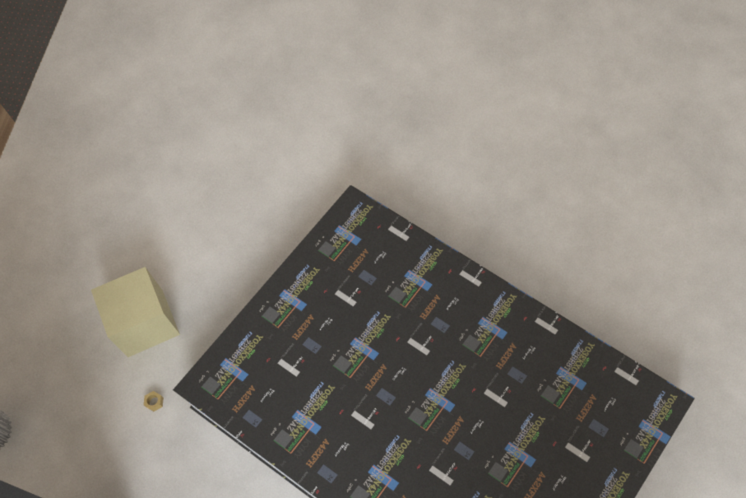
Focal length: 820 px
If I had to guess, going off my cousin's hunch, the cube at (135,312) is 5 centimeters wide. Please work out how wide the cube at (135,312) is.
roughly 3.6 centimeters
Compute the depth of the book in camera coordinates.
roughly 43.5 centimeters
